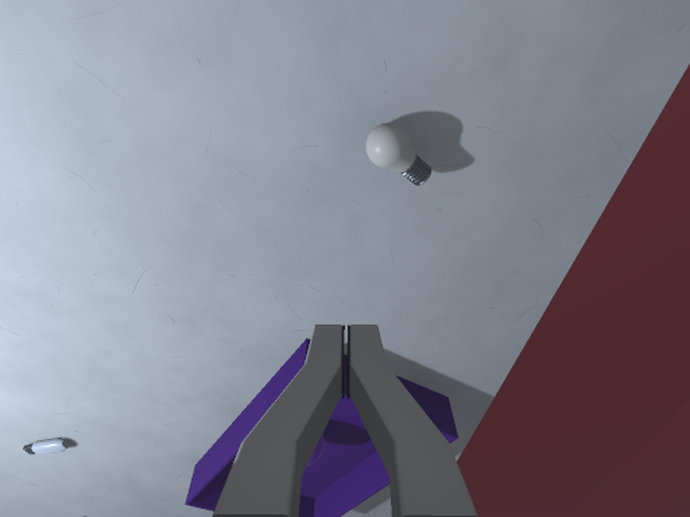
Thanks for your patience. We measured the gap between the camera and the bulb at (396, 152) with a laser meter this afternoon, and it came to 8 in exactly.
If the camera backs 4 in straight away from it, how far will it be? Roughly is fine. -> 12 in
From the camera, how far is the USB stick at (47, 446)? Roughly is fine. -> approx. 15 in
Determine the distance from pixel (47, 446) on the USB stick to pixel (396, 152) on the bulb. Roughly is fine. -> approx. 16 in
